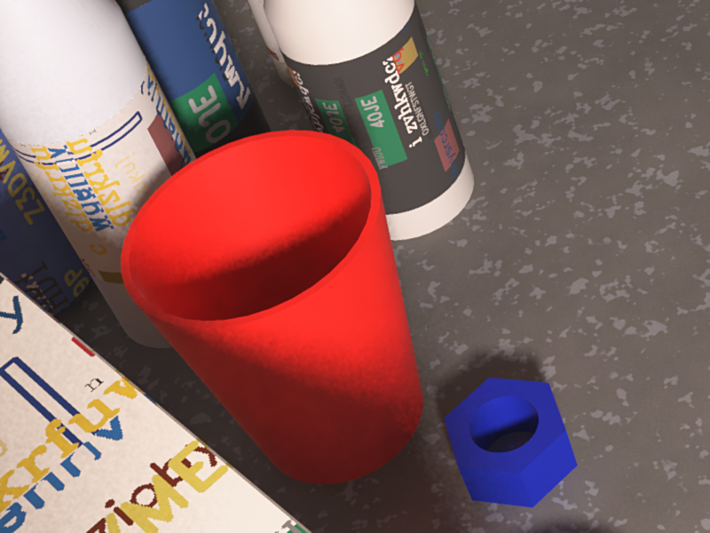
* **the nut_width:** 0.038 m
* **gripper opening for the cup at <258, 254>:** 0.082 m
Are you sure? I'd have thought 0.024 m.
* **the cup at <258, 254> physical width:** 0.082 m
